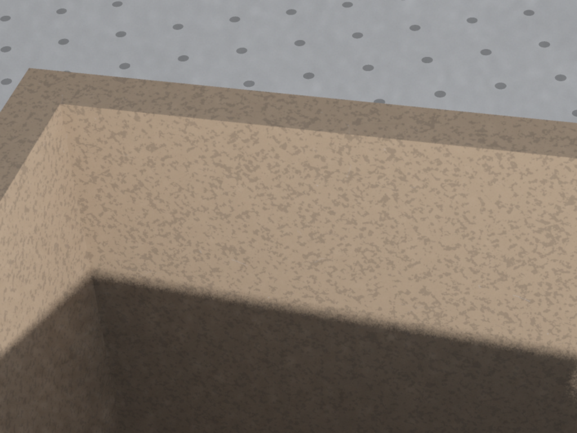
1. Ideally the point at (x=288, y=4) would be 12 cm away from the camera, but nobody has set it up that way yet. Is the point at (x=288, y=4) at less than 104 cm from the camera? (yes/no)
yes
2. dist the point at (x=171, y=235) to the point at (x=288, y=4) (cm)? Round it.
34 cm
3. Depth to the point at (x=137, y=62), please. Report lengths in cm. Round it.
63 cm
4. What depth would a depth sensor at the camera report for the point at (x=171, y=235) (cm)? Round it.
33 cm
